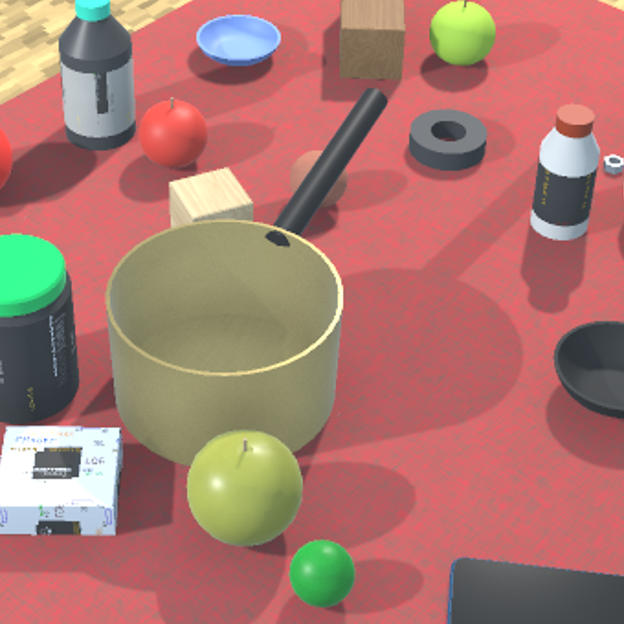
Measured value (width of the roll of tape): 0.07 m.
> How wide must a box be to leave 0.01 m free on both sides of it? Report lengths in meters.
0.09 m
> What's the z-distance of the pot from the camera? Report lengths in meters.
1.33 m
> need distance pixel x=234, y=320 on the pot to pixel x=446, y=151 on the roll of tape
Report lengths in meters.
0.29 m
